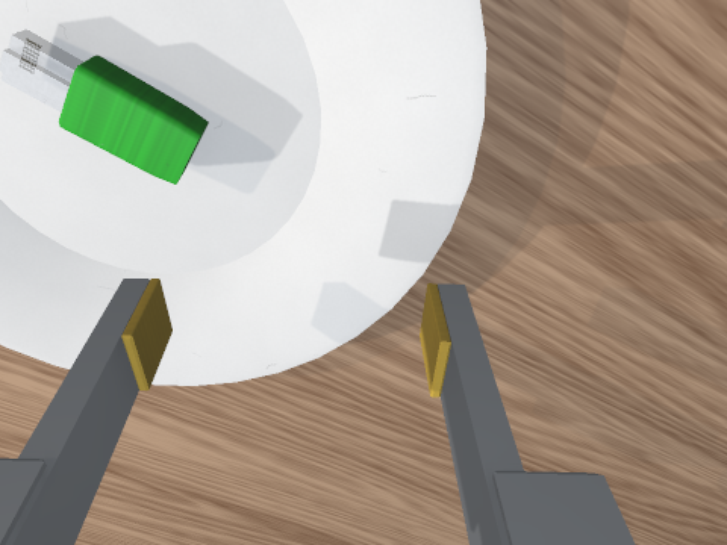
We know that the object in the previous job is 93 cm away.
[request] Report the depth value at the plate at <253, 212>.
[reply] Approx. 14.6 cm.
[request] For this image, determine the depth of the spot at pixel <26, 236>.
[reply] Approx. 14.5 cm.
